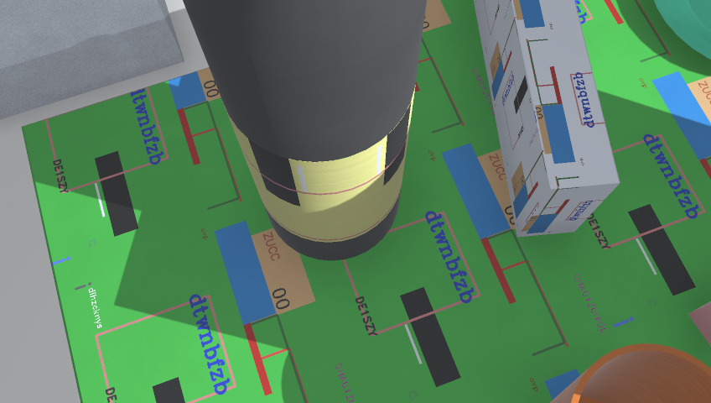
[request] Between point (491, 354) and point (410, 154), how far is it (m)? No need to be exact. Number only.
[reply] 0.14
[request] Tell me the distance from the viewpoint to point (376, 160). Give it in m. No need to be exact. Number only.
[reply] 0.31
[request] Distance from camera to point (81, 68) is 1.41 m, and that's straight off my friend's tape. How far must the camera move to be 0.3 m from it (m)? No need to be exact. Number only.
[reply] 1.11
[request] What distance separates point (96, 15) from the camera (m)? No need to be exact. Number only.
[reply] 1.29
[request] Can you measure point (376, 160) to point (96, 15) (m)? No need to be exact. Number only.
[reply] 1.15
